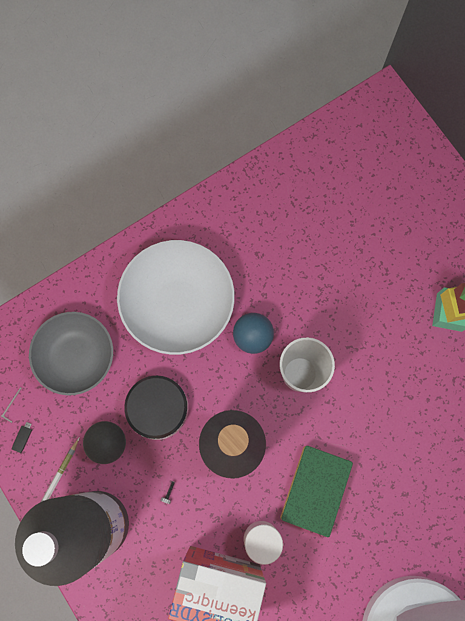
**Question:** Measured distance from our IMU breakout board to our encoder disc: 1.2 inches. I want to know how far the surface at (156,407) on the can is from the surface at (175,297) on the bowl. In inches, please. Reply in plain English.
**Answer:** They're about 6.4 inches apart.

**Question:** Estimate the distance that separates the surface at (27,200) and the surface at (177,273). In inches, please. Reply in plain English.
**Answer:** Close to 36.4 inches.

